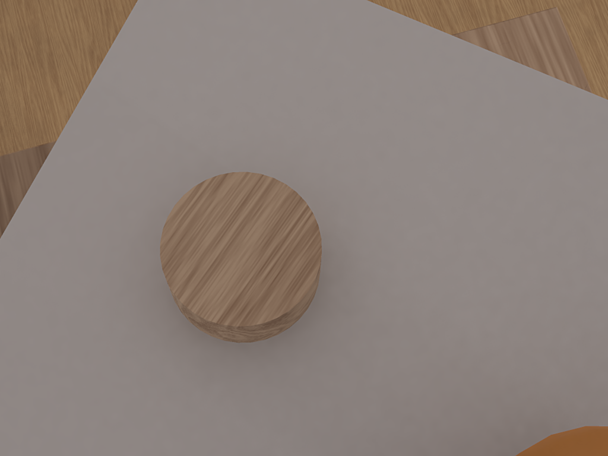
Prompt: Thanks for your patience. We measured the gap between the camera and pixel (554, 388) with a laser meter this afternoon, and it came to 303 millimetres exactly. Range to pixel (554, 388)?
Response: 303 millimetres

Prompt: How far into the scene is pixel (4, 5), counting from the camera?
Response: 1765 millimetres

